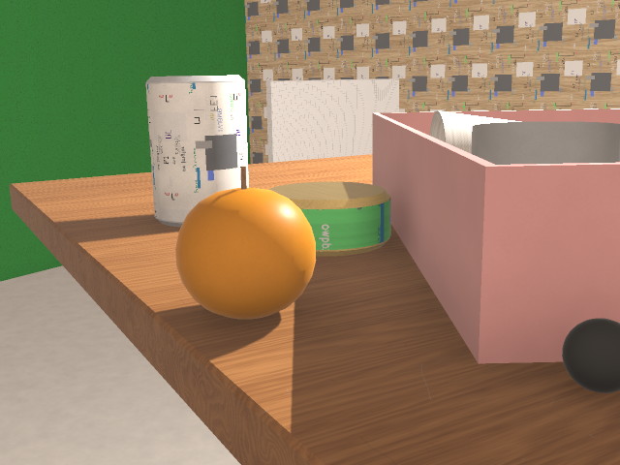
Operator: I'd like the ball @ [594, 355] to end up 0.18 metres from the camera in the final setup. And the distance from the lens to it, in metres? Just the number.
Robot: 0.23
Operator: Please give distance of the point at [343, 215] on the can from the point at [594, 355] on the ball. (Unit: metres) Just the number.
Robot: 0.21
